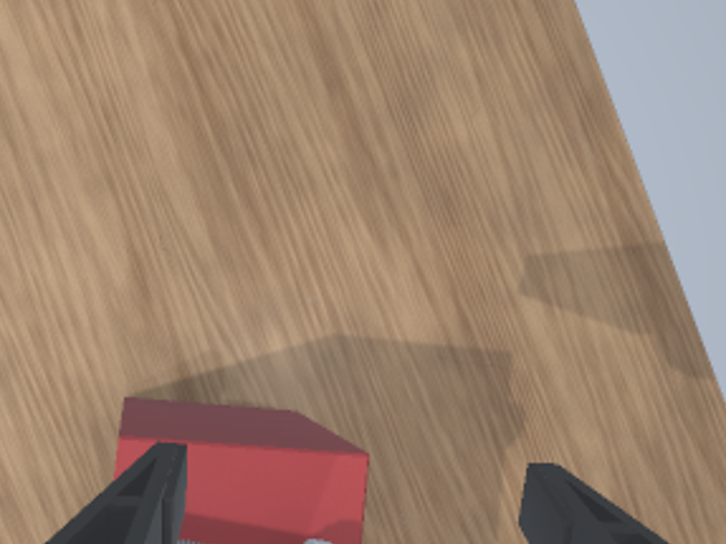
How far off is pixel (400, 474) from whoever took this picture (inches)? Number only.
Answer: 12.2
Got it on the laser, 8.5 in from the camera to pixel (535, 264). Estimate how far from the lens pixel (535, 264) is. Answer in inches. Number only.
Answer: 8.5
